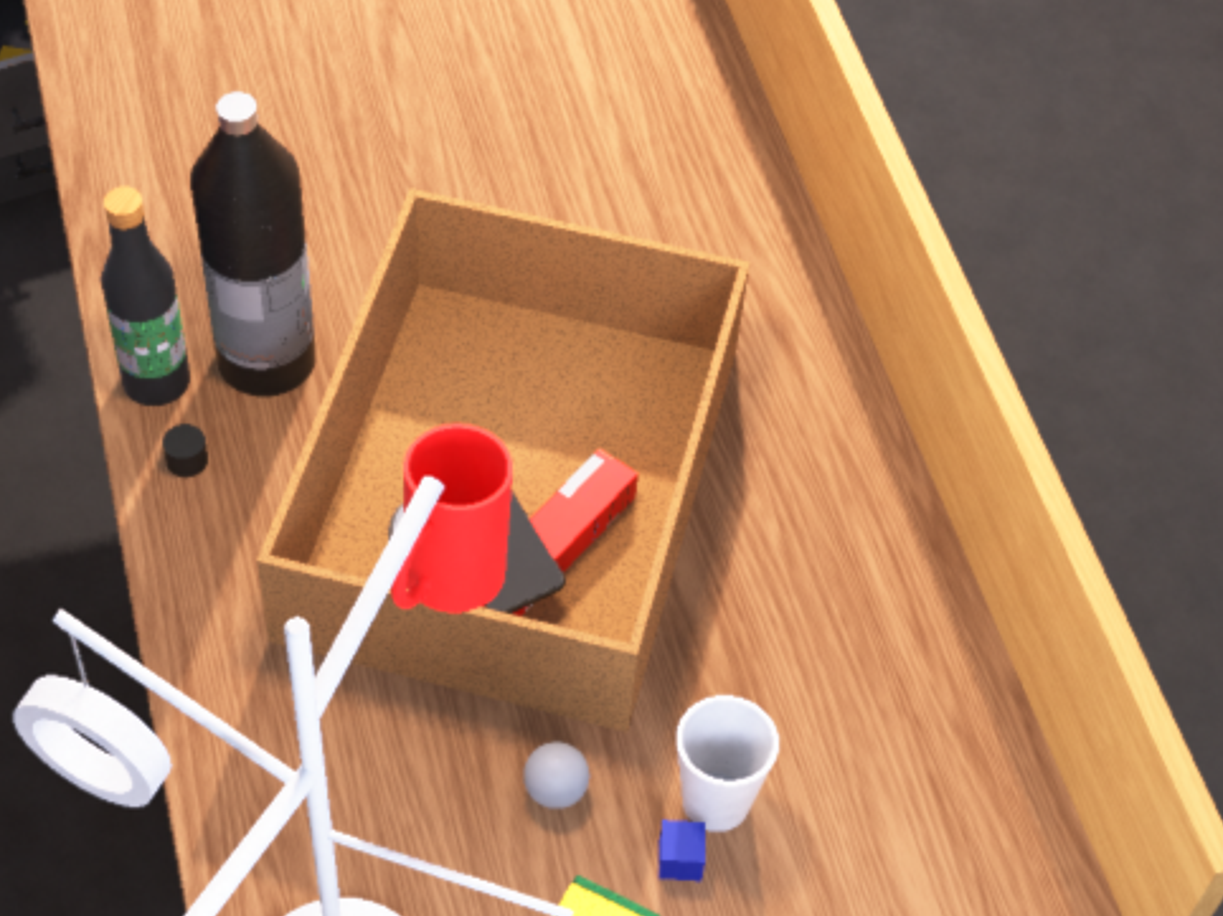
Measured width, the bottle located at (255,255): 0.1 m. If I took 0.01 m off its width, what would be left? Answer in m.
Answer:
That comes to 0.09 m.
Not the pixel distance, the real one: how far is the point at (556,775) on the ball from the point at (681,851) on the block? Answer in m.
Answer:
I get 0.13 m.
